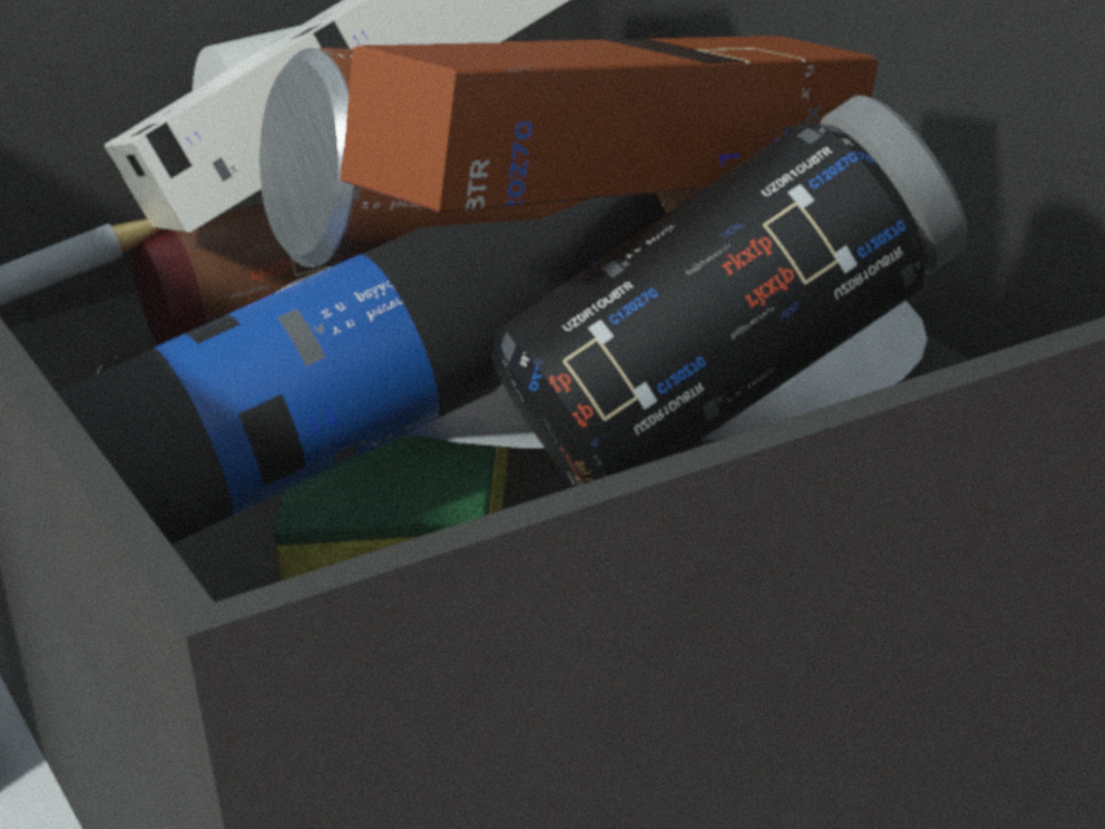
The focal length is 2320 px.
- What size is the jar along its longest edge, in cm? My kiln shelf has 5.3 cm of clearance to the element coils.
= 14.7
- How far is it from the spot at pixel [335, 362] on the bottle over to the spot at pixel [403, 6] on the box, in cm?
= 19.8
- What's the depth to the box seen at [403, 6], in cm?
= 87.1
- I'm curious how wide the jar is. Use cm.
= 6.3
